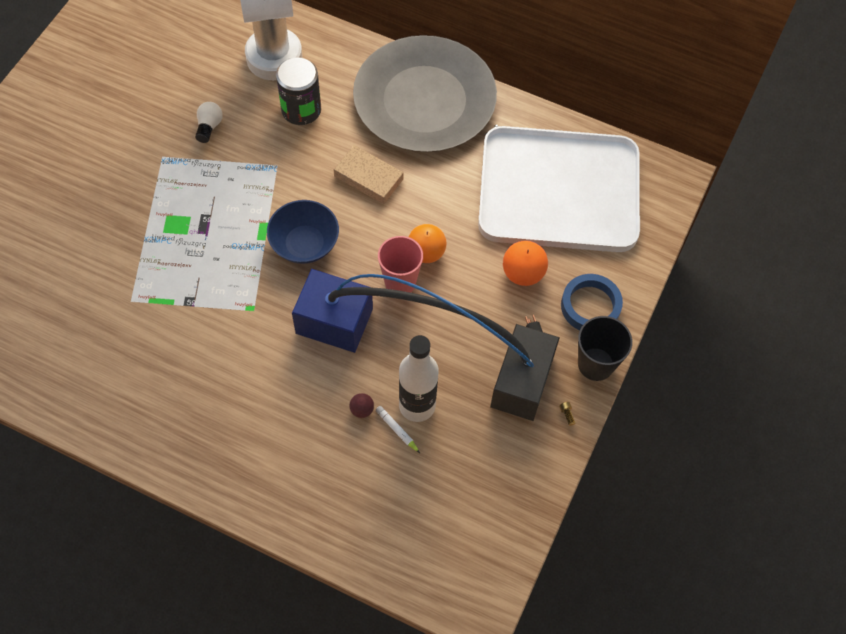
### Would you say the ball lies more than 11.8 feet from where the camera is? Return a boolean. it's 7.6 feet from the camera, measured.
False

